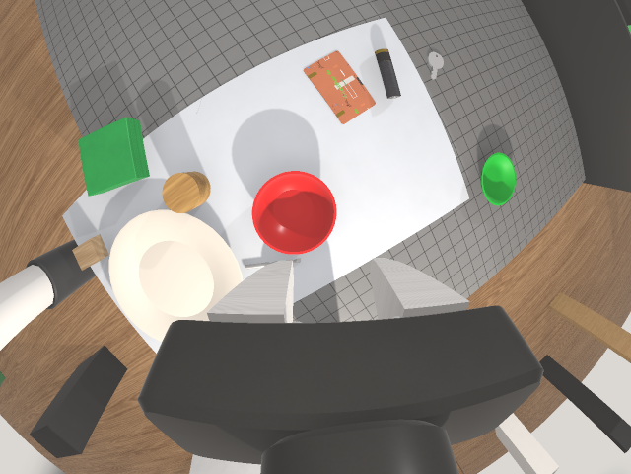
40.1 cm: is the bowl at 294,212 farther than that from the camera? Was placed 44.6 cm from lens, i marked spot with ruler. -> Yes
